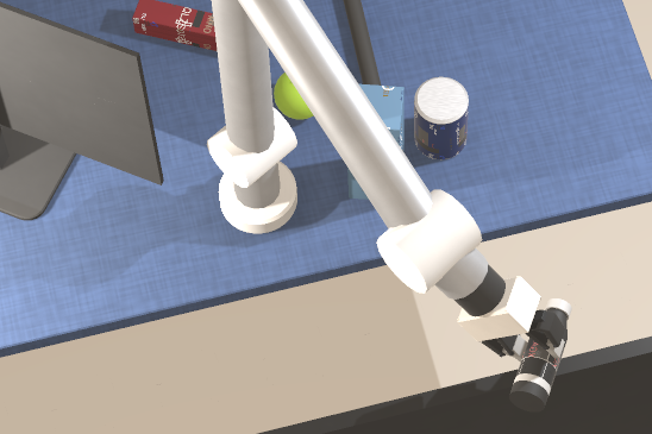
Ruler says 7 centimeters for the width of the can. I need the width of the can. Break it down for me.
Real size ≈ 7.0 cm (given)
So the width is 7.0 cm.
